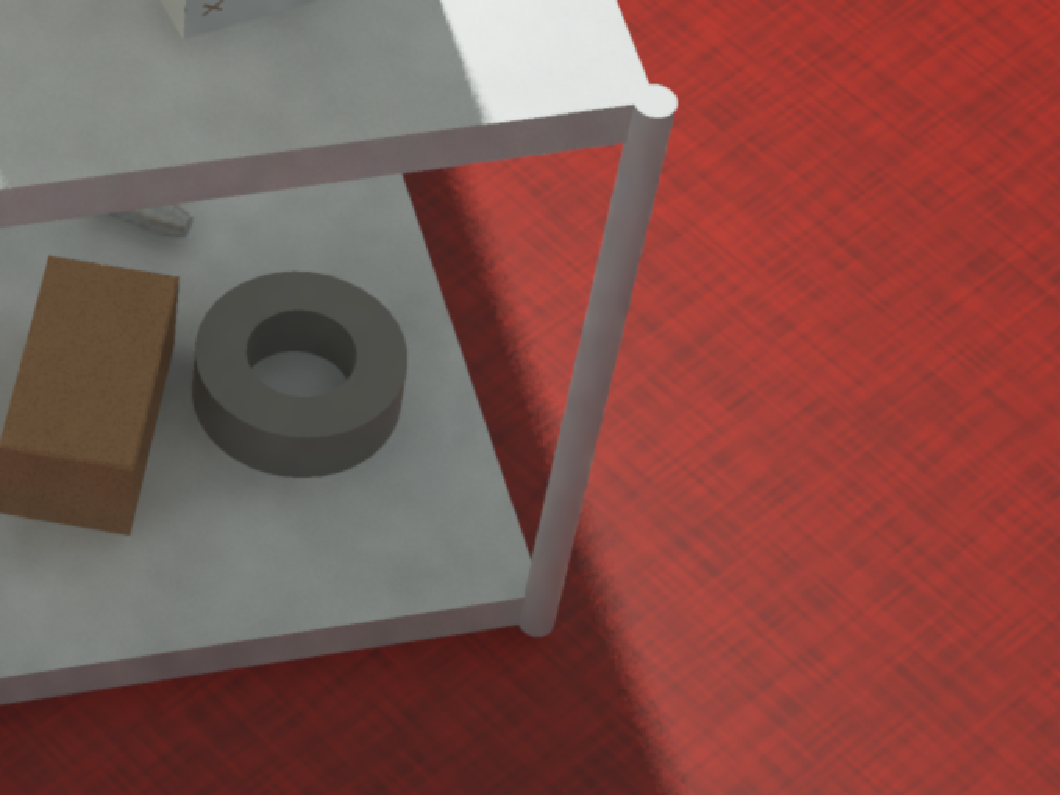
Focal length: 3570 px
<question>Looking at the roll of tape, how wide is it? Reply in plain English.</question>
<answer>Around 6.1 centimeters across.</answer>
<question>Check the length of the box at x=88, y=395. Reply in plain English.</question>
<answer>I'd put the box at x=88, y=395 at 7.7 centimeters.</answer>
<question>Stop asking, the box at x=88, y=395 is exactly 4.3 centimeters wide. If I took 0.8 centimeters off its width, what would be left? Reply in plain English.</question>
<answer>That comes to 3.5 centimeters.</answer>
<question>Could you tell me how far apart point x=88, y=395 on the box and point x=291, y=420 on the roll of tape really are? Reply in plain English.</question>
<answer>6.2 centimeters</answer>
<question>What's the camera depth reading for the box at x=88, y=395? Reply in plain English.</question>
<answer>Depth: 104.1 centimeters.</answer>
